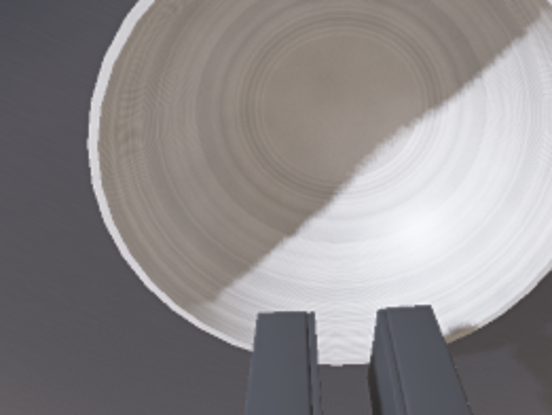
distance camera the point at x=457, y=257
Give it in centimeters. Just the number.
17.9
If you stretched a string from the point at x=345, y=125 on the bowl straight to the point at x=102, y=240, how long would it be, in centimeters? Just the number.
13.3
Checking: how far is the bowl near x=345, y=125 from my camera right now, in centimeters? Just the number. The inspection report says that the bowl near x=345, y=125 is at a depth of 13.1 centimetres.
13.1
